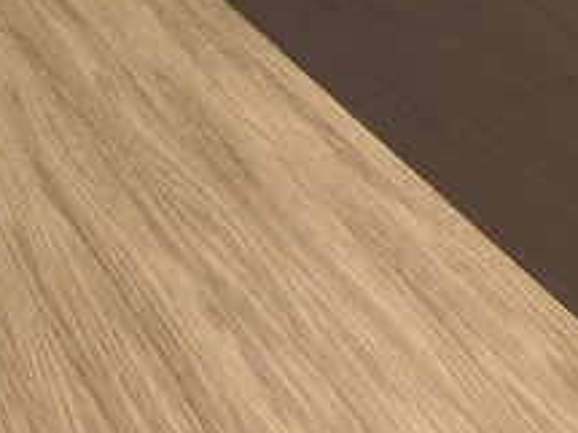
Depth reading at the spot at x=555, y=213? 835 mm.
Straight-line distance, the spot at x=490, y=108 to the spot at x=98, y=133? 390 mm.
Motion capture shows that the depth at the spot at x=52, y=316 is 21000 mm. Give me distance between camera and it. About 478 mm, going by the photo. Is 21000 mm a typo?
